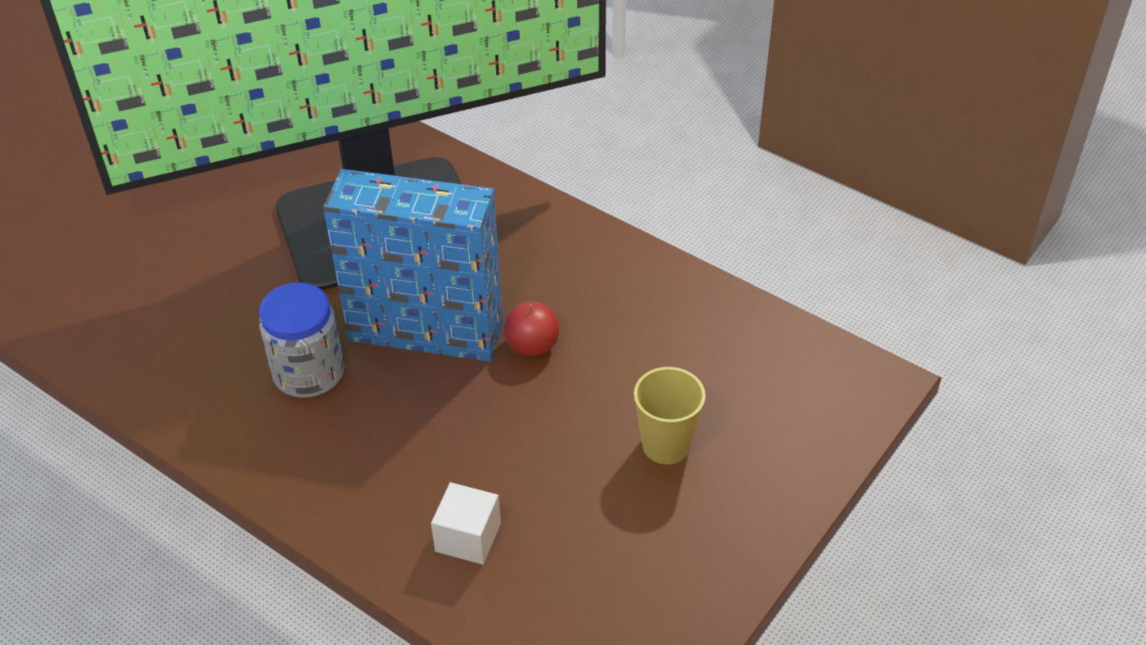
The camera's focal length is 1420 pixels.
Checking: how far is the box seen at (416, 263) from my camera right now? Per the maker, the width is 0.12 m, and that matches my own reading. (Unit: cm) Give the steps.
Actual span ≈ 12.0 cm (from the question)
Edge pixels: (332, 254), (499, 276)
Span in the image = √((499 - 332)² + (276 - 254)²) = 168 px
Distance = focal length × actual span / span in the image = 1420 × 12.0 / 168 = 101.4 cm
